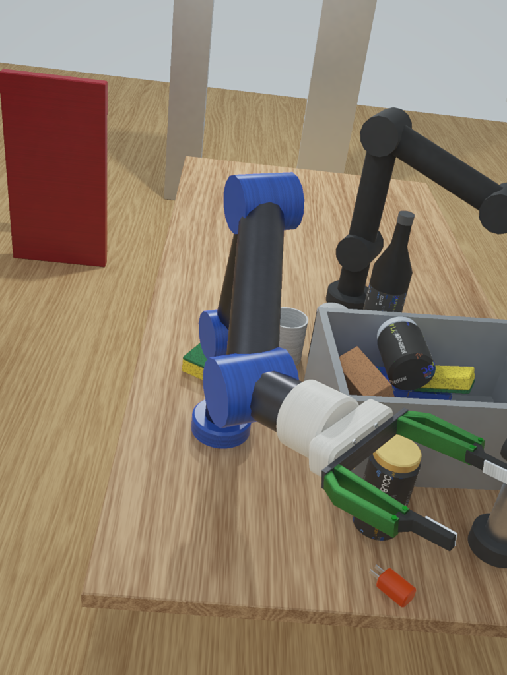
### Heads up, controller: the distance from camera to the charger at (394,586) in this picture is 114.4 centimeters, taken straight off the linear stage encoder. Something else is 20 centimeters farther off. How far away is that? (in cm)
It works out to 134.4 centimeters.

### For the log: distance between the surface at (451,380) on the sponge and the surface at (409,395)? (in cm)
It comes to 10.1 centimeters.

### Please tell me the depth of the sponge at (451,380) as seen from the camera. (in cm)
Depth: 141.2 centimeters.

